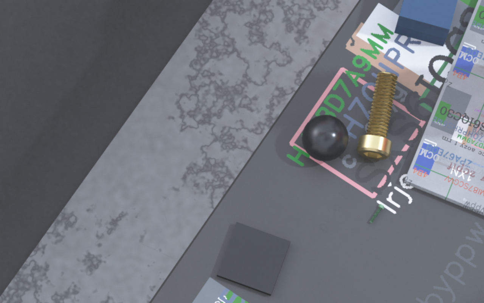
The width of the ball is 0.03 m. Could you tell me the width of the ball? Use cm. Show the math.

Actual size ≈ 3.0 cm (from the question)
Answer: 3.0 cm
